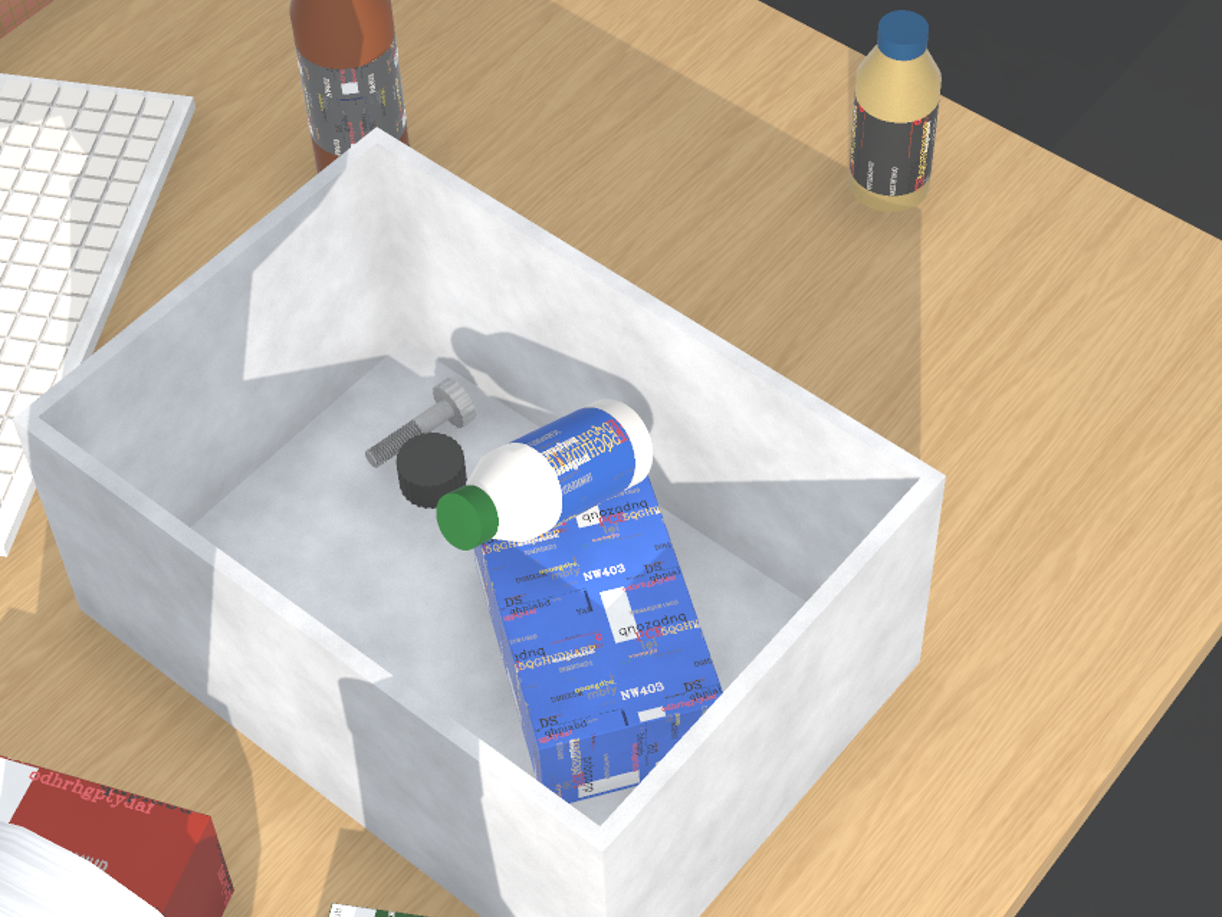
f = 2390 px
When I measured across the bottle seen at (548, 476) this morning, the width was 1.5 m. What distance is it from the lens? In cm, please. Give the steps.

1.5 m can't be right, so I'll go by the picture.
Physical size ≈ 4.8 cm
Edge pixels: (522, 436), (564, 521)
Size in pixels = √((564 − 522)² + (521 − 436)²) = 95 px
Depth = focal length × physical size / size in pixels = 2390 × 4.8 / 95 = 120.8 cm
